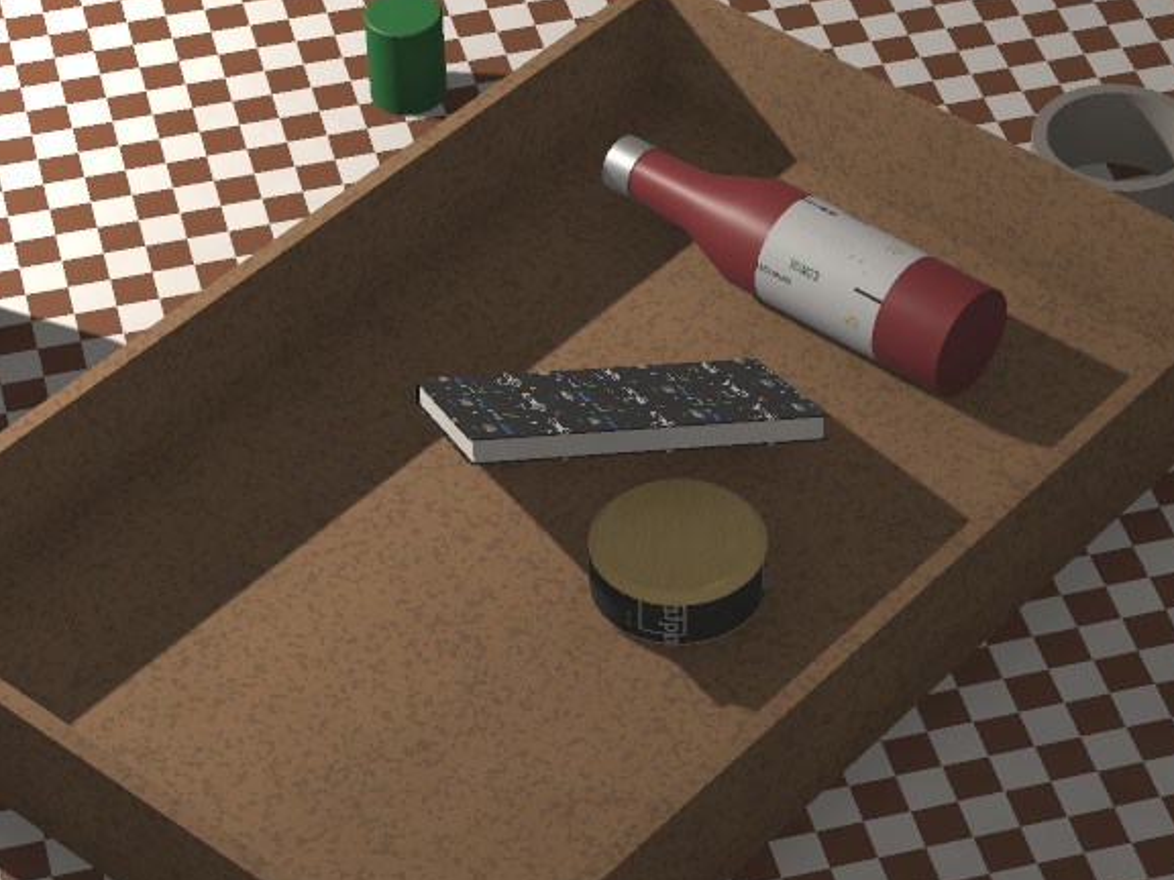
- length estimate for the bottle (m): 0.24
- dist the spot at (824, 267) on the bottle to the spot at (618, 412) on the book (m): 0.16
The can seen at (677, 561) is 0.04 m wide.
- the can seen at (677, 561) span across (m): 0.04
